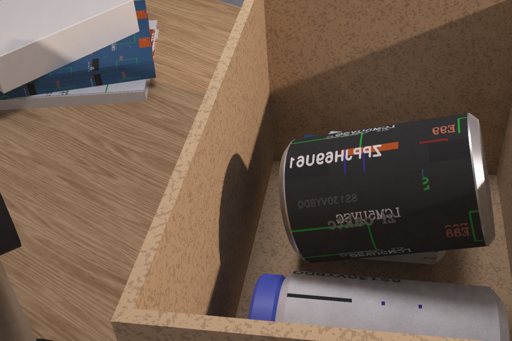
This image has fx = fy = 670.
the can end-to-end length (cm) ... 11
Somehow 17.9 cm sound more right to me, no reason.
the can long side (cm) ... 11
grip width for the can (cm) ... 7.1
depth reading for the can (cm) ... 35
